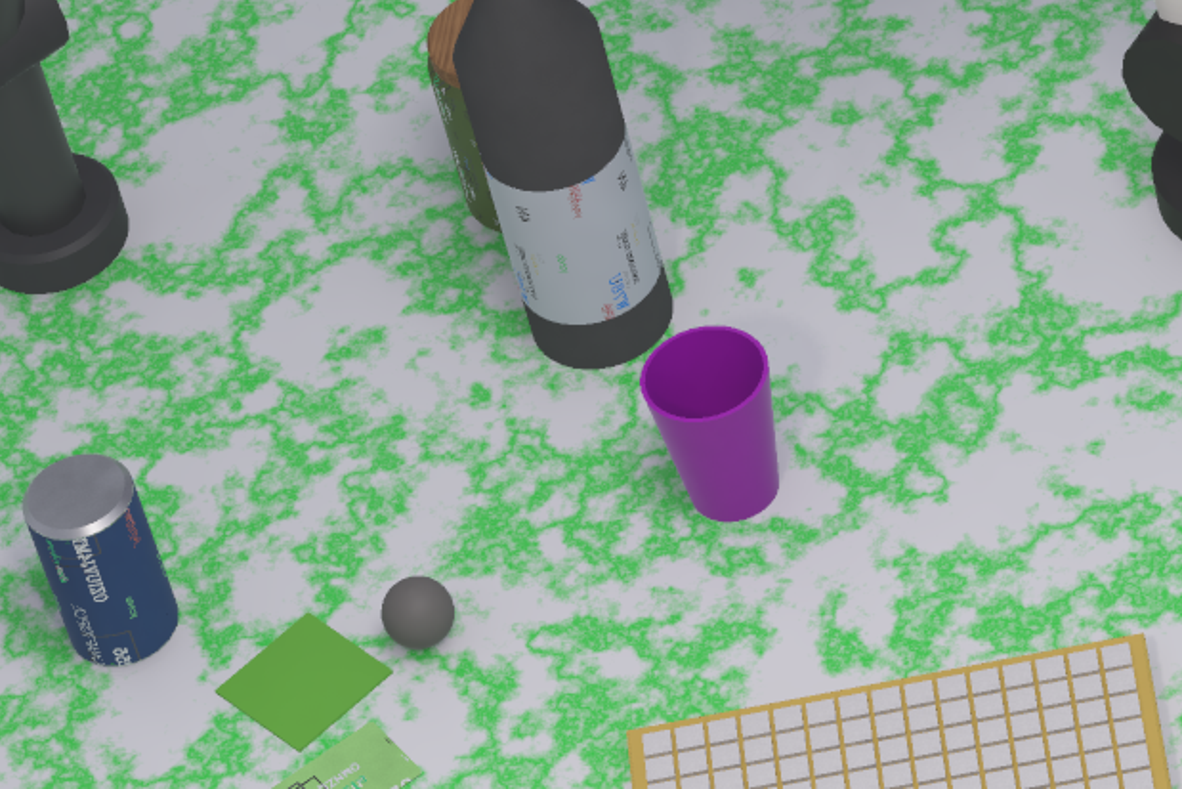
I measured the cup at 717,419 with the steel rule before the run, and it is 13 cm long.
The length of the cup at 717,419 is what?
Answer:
13 cm, as you mentioned.
